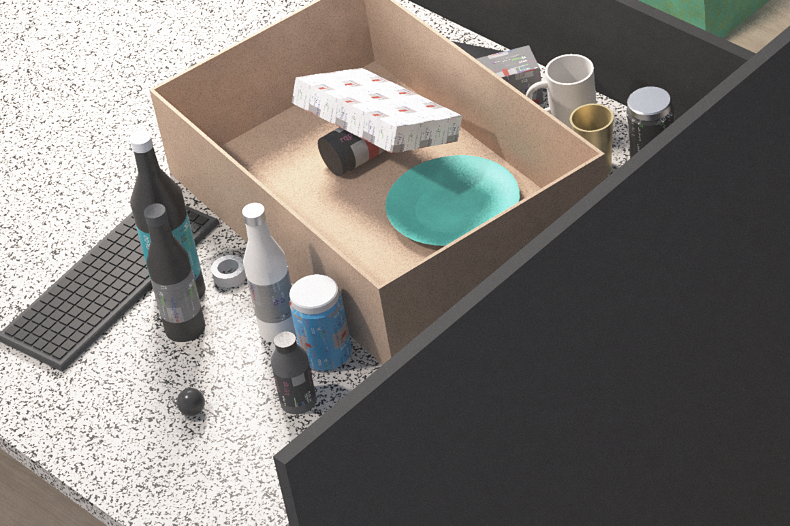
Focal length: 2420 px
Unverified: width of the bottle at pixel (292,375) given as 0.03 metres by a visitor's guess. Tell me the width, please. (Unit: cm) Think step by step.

Distance from the camera ≈ 332.7 cm
Opposite edges: (273, 377), (310, 368)
Span in the image = √((310 - 273)² + (377 - 368)²) = 38 px
Real span = distance from the camera × span in the image / focal length = 332.7 × 38 / 2420 = 5.2 cm
